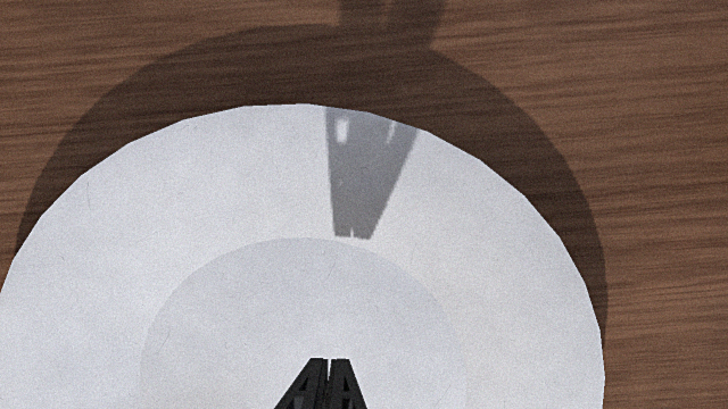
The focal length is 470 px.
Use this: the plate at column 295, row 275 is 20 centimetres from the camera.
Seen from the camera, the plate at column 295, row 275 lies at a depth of 20 centimetres.
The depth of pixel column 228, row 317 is 20 centimetres.
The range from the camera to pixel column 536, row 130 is 19 centimetres.
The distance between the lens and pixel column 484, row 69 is 19 centimetres.
